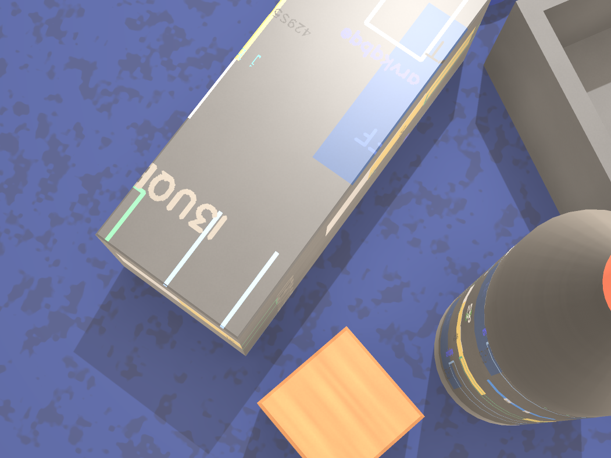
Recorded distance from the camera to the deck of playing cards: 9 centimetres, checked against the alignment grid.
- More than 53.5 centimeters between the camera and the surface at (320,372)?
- No.
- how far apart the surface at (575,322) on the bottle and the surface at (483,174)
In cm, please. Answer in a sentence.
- I'd say 20.4 centimeters.
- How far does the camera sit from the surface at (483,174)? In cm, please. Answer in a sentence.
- Its depth is about 50.3 centimeters.
